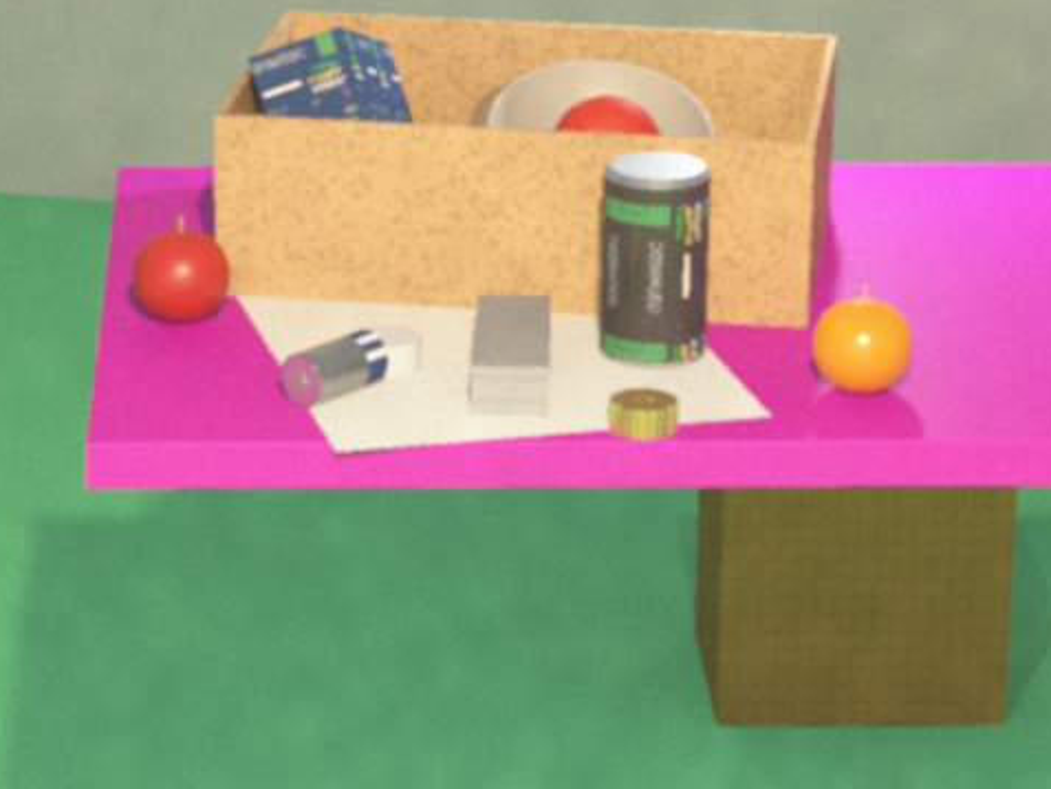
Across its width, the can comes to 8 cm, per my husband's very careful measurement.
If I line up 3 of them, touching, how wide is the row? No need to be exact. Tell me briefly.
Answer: It works out to 24 cm.
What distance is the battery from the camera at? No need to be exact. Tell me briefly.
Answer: 320 cm.
